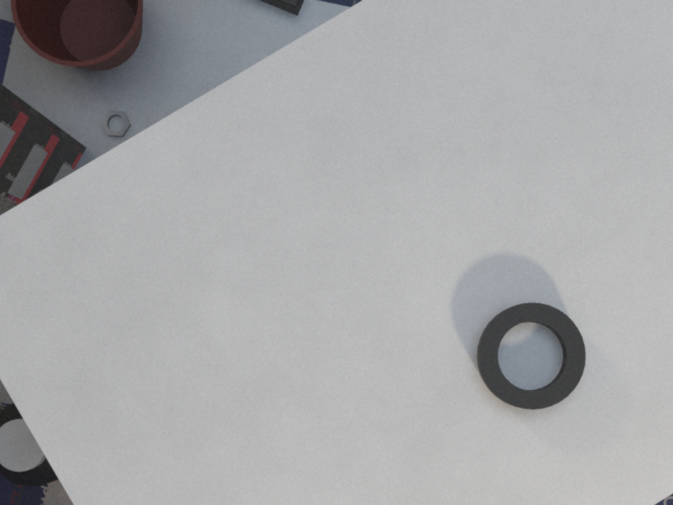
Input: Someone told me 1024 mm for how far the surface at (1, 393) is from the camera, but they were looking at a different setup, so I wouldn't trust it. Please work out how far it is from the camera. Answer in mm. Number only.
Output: 1227
